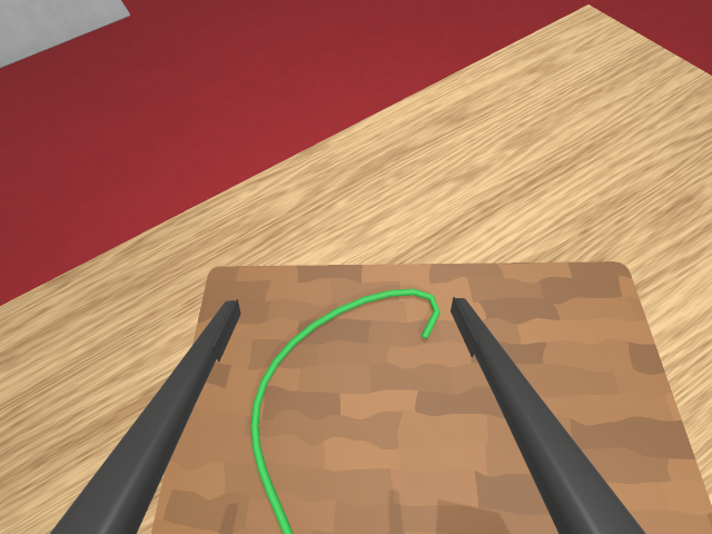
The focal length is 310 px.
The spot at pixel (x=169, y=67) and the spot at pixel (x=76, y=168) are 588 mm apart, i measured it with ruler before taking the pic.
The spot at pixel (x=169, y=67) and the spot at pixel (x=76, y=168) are 588 mm apart.
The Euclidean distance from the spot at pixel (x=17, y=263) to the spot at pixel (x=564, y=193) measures 1493 mm.
